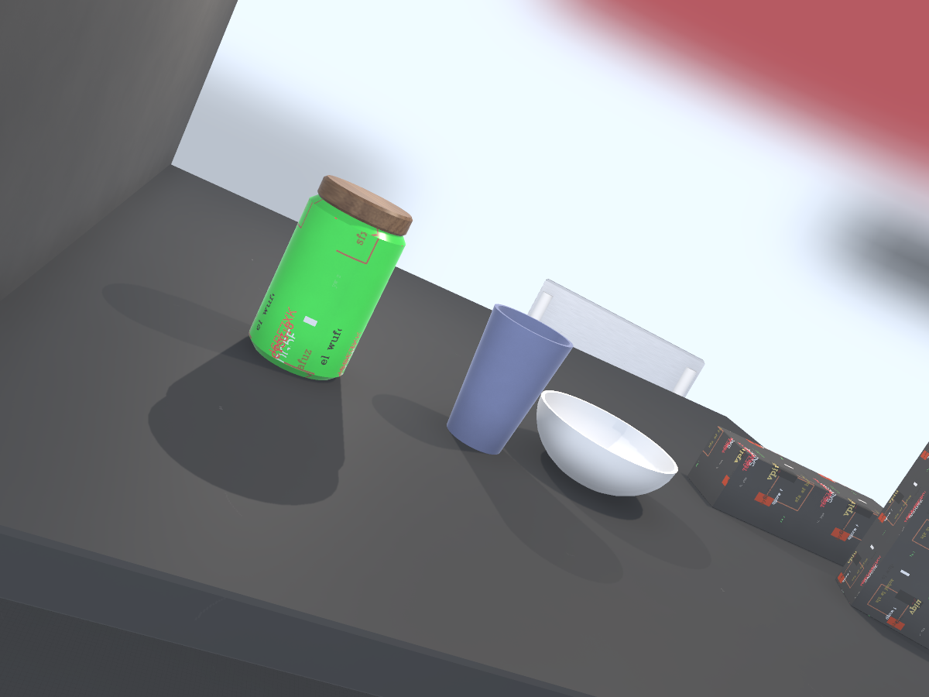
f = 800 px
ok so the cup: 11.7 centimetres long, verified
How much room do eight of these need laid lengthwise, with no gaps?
93.6 centimetres
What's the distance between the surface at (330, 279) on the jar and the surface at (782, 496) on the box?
51.2 centimetres
